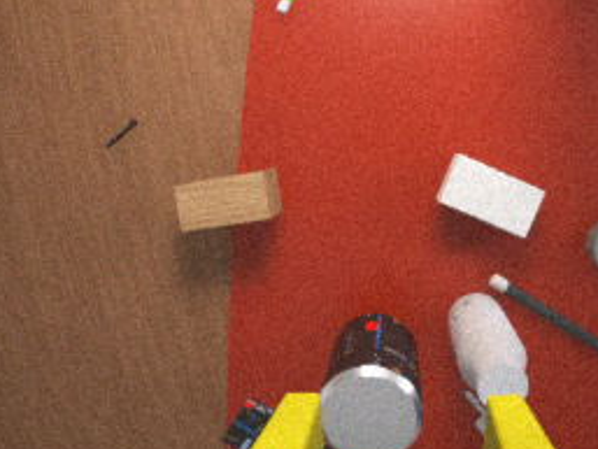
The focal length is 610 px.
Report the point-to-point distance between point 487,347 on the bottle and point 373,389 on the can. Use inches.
2.9
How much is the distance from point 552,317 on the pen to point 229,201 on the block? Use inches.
10.2
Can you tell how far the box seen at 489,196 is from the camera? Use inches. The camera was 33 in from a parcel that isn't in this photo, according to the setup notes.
16.3
